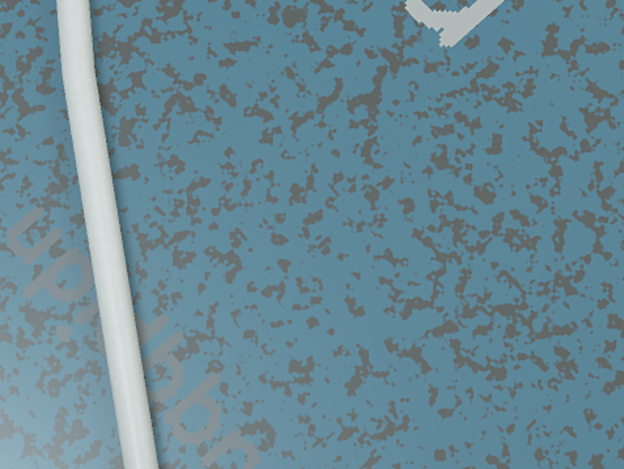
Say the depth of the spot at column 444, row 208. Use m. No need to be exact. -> Around 0.28 metres.
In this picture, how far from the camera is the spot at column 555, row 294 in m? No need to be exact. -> Around 0.27 metres.
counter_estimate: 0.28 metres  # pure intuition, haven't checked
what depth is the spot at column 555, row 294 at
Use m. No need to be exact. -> Around 0.27 metres.
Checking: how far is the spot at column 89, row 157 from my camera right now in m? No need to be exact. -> Around 0.27 metres.
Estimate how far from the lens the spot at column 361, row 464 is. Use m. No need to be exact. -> Around 0.27 metres.
